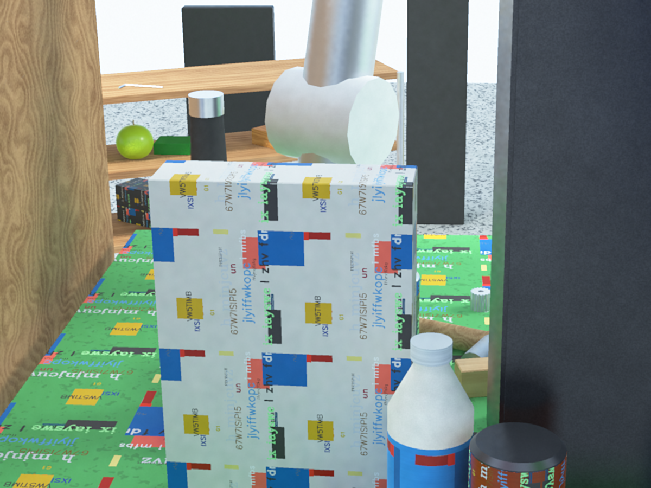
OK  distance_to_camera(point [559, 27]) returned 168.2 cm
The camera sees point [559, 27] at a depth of 168.2 cm.
